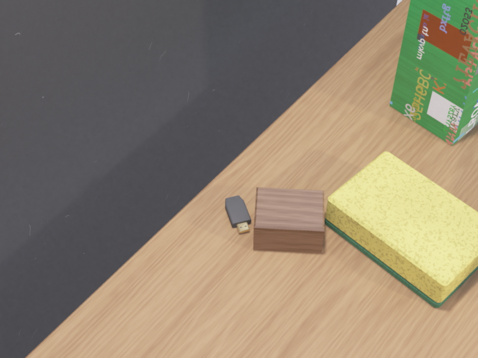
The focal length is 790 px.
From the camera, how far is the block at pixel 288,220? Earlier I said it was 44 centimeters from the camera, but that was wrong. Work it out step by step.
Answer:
True size ≈ 4.8 cm
Opposite edges: (254, 218), (324, 222)
Apparent size = √((324 - 254)² + (222 - 218)²) = 70 px
Depth = focal length · true size / apparent size = 790 · 4.8 / 70 = 54.2 cm
